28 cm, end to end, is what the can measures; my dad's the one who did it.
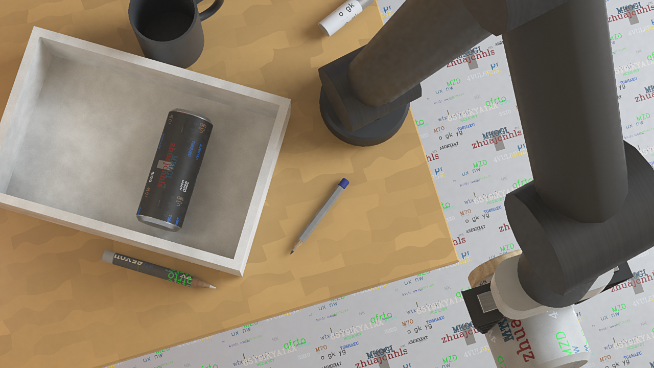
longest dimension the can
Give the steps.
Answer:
Actual size = 28.0 cm (from the question)
No estimate is needed, so the answer is 28.0 cm.
